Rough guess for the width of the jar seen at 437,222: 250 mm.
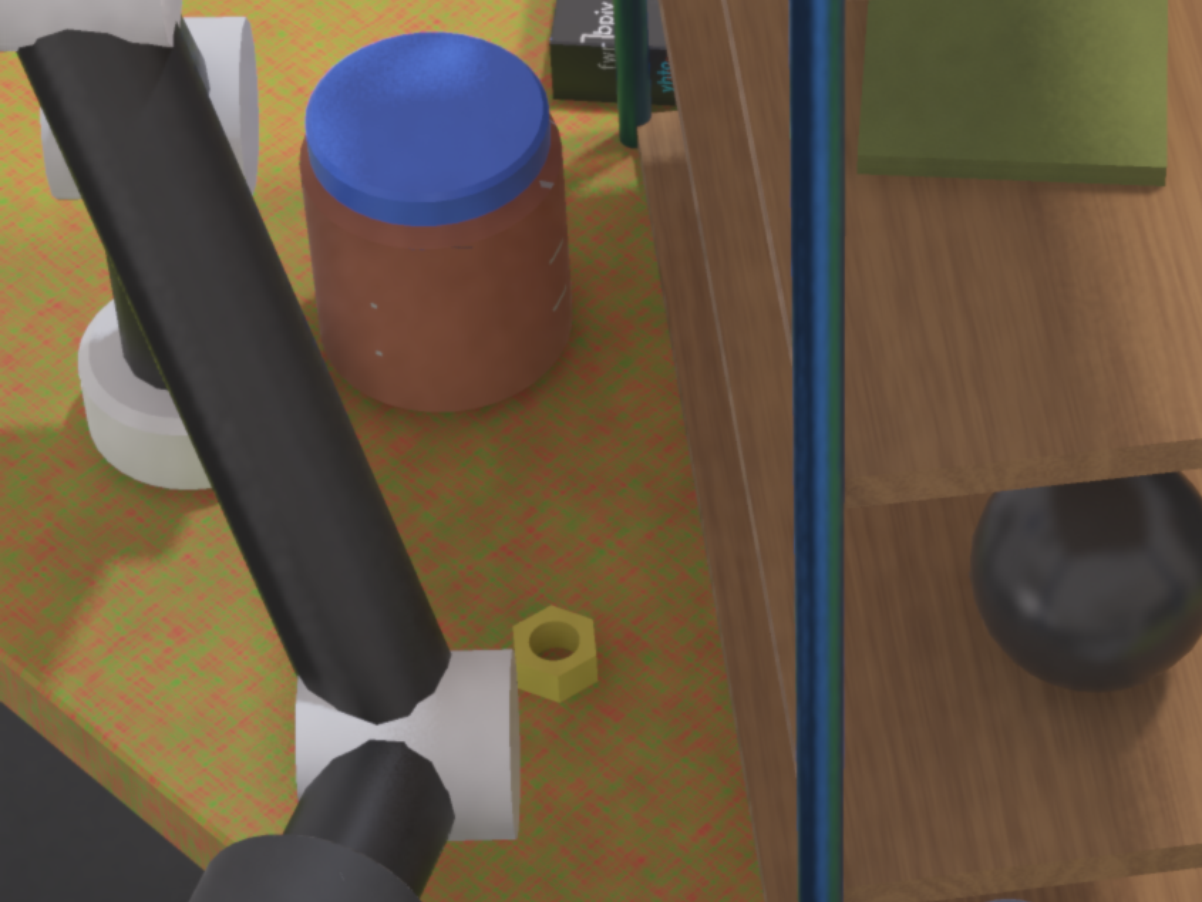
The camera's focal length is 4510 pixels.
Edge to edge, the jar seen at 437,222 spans 84 mm.
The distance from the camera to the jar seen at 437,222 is 1455 mm.
